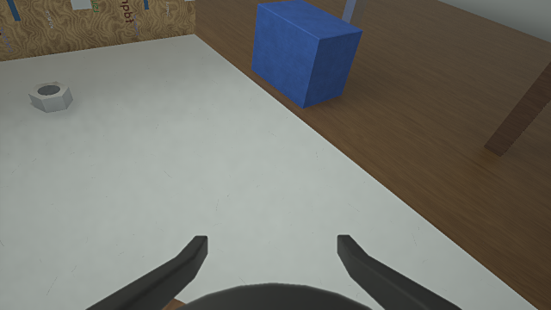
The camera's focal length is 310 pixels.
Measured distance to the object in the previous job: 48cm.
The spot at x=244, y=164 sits 37.9cm from the camera.
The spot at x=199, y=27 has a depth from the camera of 229.1cm.
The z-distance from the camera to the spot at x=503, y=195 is 139.8cm.
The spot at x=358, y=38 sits 160.6cm from the camera.
